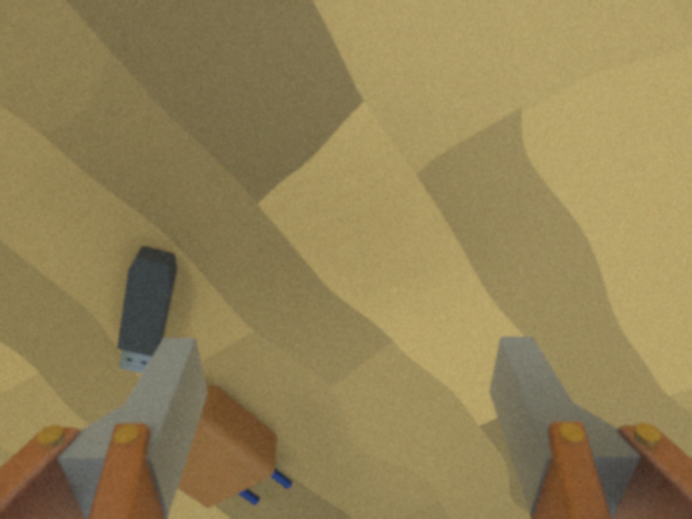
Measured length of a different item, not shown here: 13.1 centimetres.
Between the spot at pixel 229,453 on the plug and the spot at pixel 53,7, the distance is 15.9 centimetres.
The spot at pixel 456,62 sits 14.7 centimetres from the camera.
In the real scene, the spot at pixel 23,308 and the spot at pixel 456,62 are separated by 17.2 centimetres, point to point.
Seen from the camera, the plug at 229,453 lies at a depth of 19.9 centimetres.
